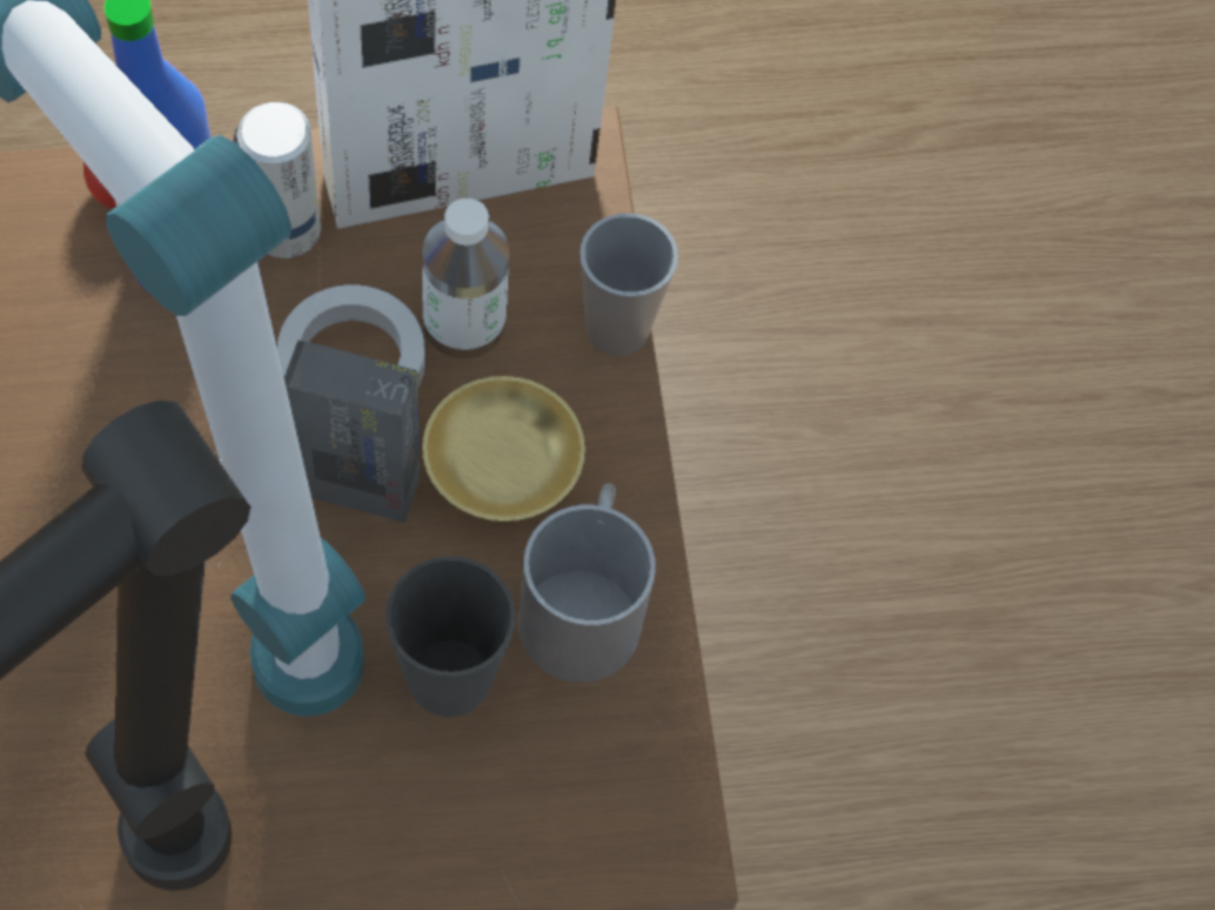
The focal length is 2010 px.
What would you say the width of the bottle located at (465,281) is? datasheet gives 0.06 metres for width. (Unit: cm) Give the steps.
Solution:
Physical size = 6.0 cm (your figure)
So the width is 6.0 cm.
